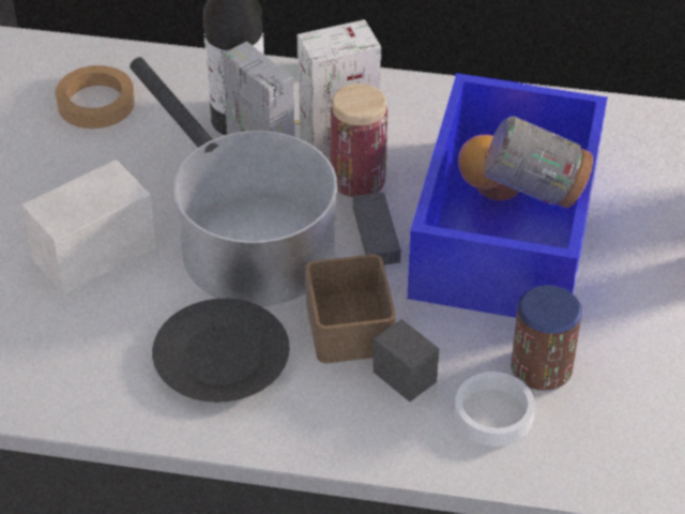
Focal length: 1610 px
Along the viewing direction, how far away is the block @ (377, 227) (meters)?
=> Around 2.1 m
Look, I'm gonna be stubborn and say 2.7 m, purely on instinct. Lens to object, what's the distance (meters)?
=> Around 2.1 m
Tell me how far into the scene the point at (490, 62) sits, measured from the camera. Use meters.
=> Around 2.7 m
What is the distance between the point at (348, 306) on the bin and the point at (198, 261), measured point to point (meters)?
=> Around 0.2 m
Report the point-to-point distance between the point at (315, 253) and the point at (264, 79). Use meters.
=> Around 0.2 m
